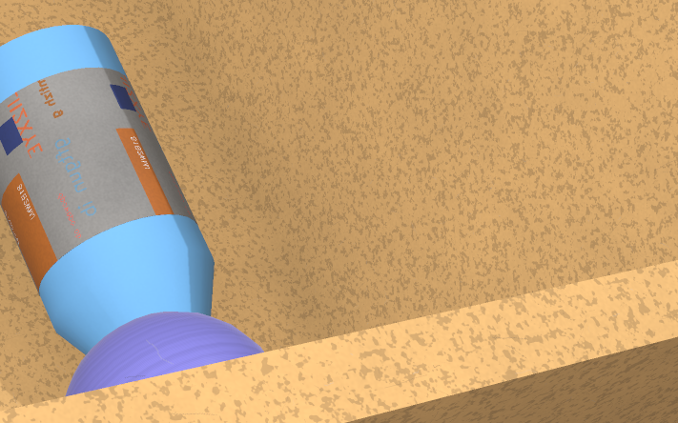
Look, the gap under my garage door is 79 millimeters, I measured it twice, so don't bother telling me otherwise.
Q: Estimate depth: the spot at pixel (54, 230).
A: About 497 millimeters from the camera.
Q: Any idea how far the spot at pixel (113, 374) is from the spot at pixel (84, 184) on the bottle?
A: Around 77 millimeters, point to point.
